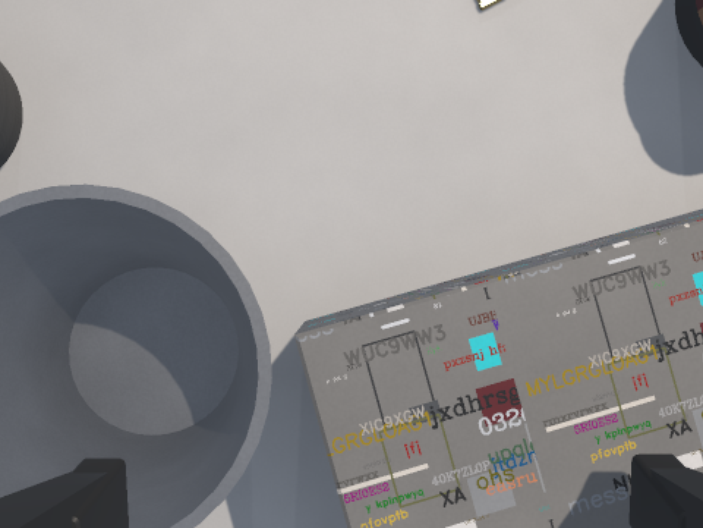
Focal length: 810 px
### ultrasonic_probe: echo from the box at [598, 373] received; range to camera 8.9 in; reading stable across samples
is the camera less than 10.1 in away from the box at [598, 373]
Yes.

